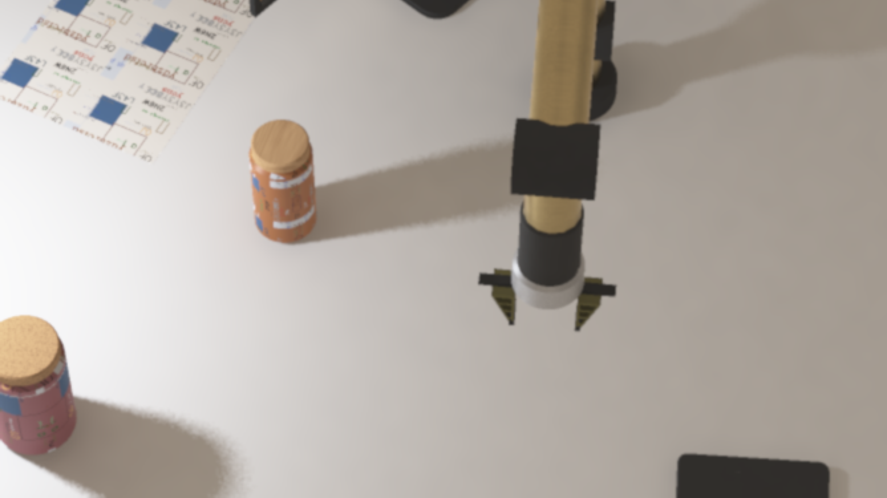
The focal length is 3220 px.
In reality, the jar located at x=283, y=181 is 0.06m wide.
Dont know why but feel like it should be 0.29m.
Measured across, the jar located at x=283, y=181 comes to 0.06m.
